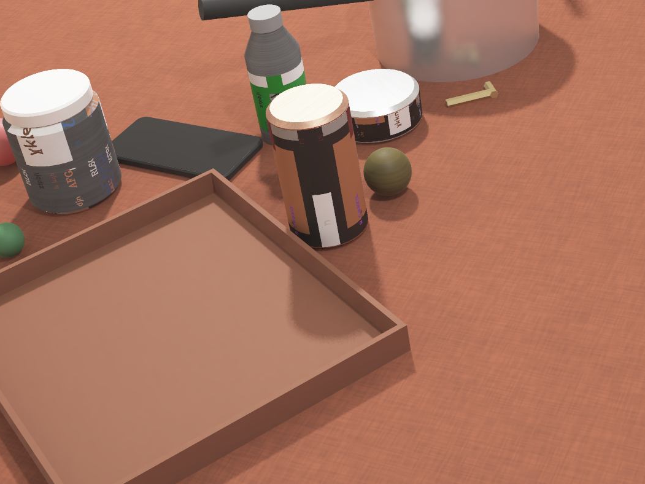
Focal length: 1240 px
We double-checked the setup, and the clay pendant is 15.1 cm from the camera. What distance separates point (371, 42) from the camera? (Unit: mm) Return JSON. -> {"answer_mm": 1297}
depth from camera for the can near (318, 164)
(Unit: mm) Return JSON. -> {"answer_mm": 964}
